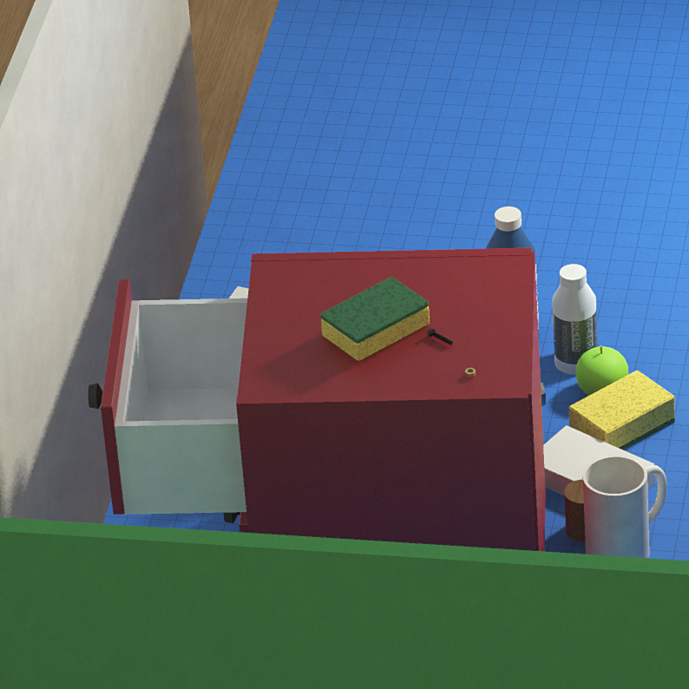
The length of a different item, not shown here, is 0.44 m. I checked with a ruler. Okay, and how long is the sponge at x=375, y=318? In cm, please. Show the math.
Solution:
Depth ~ 484.3 cm
Edge pixels: (331, 341), (418, 295)
Size in pixels = sqrt((418 - 331)**2 + (341 - 295)**2) = 98 px
Focal length ~ 4650 px
Real size = depth * size in pixels / focal length = 484.3 * 98 / 4650 = 10.2 cm
